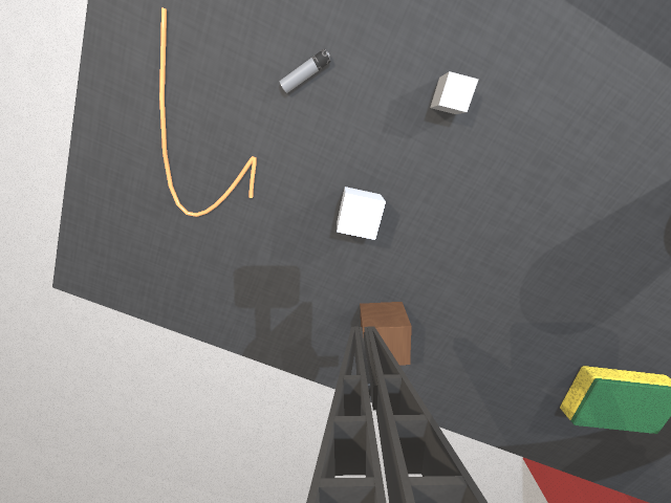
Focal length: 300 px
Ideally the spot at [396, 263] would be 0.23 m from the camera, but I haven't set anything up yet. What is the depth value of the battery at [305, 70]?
0.237 m
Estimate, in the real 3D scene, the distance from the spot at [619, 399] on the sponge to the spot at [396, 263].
0.305 m
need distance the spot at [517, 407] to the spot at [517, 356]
0.082 m
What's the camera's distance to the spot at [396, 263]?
0.307 m
